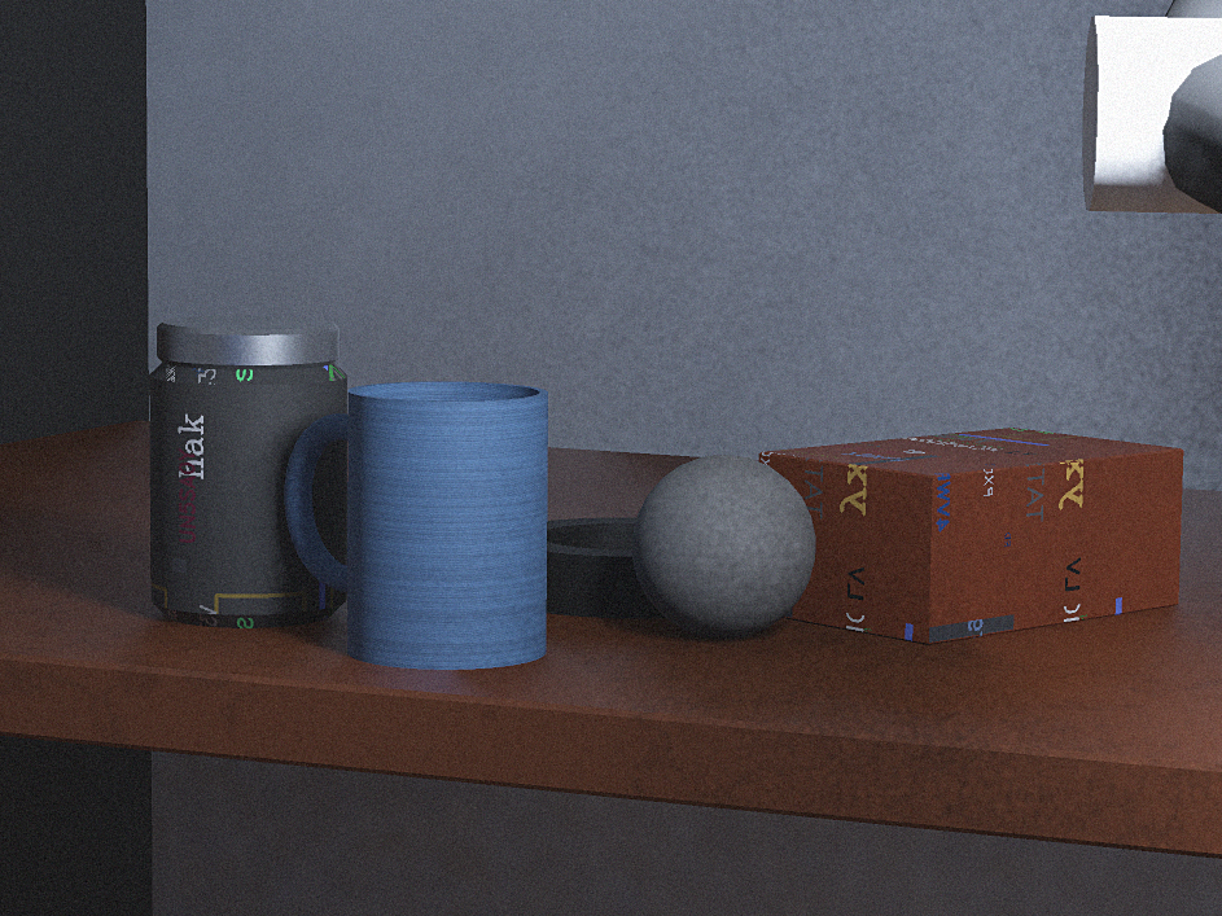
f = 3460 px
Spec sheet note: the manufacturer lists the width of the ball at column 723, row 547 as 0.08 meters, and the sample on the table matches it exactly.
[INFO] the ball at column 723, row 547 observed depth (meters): 1.51
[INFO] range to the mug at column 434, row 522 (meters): 1.45
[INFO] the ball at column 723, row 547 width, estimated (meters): 0.08
